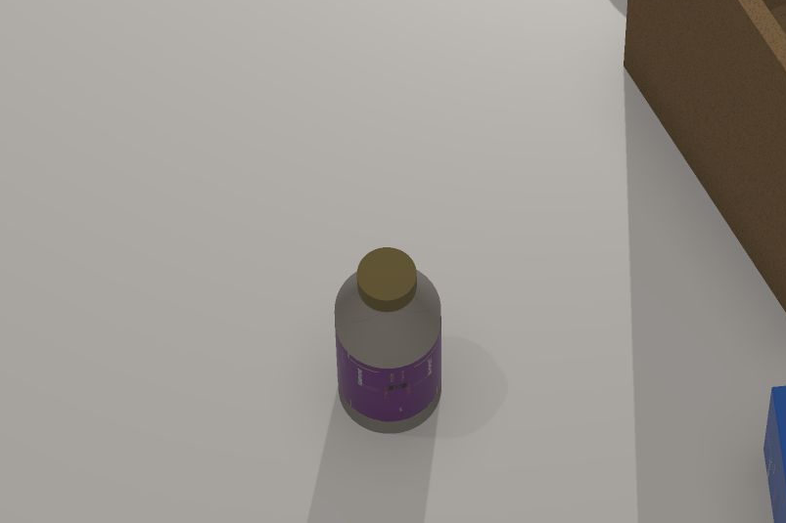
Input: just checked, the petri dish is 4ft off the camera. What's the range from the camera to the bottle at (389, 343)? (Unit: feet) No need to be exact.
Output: 8
